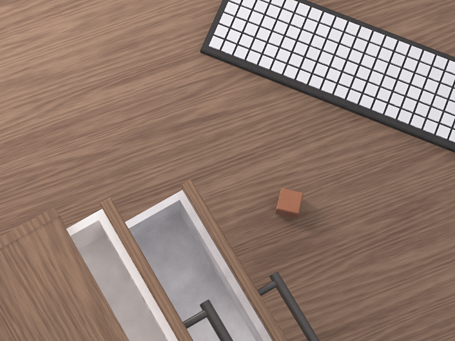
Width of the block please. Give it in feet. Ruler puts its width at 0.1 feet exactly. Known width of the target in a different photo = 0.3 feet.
0.1
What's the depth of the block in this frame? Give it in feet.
4.7
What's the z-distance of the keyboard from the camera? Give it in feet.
4.9
